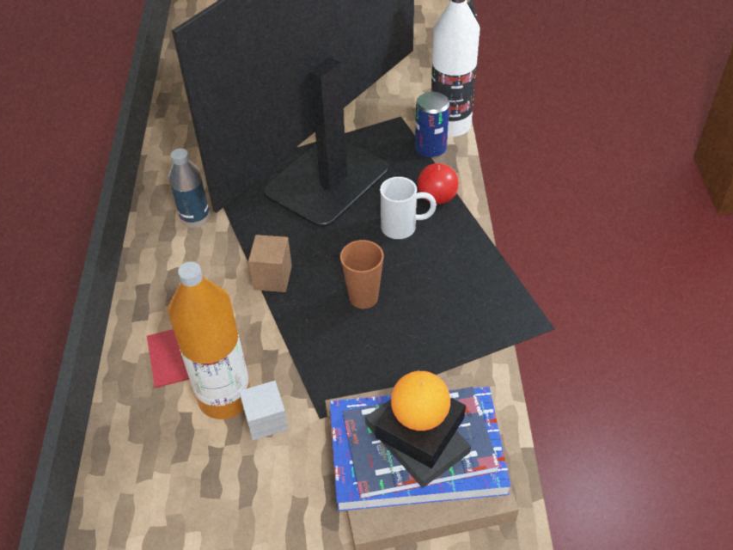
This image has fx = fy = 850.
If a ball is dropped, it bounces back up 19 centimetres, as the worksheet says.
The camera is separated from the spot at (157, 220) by 165 centimetres.
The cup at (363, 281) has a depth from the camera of 142 centimetres.
